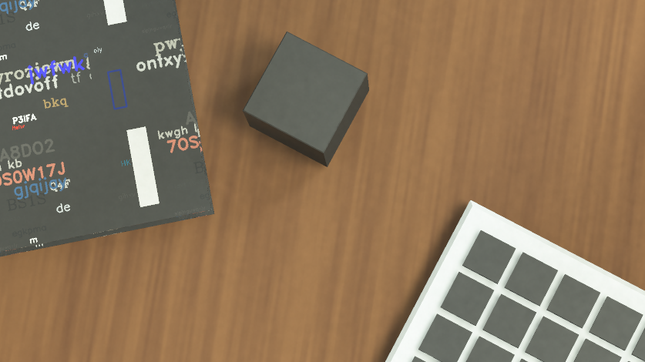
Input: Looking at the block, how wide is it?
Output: Around 41mm
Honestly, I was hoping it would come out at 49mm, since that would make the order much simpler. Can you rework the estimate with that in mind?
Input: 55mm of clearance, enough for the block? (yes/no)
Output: Yes
